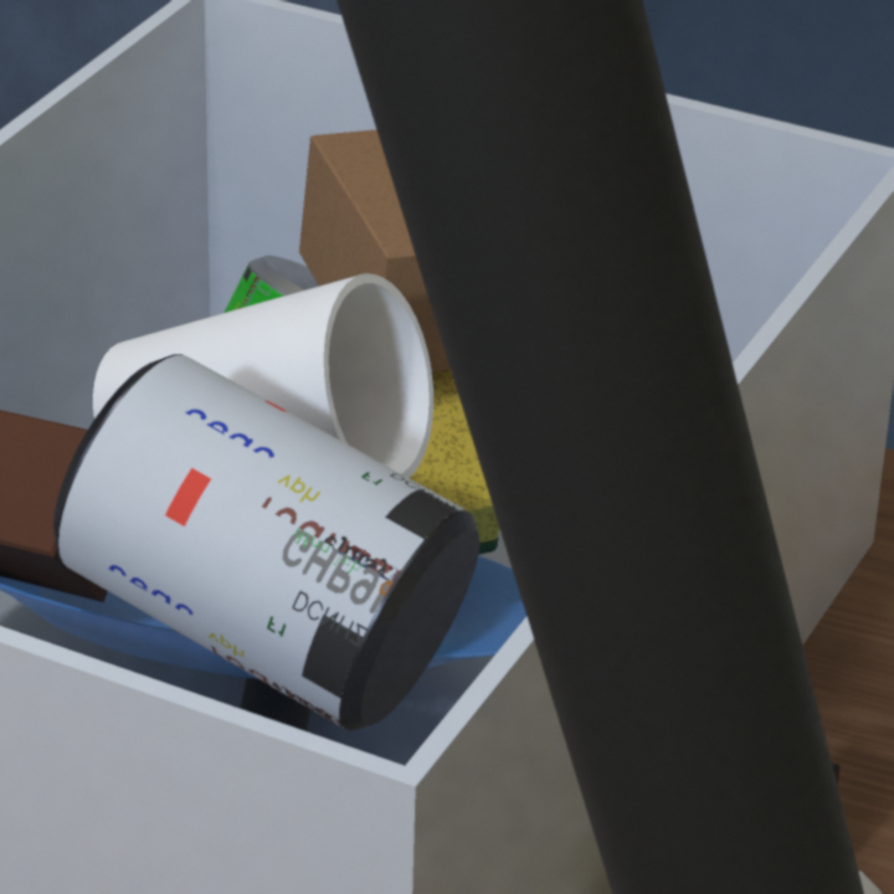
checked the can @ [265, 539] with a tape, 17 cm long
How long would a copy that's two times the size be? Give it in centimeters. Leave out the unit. 34
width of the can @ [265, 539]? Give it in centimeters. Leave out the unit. 9.8
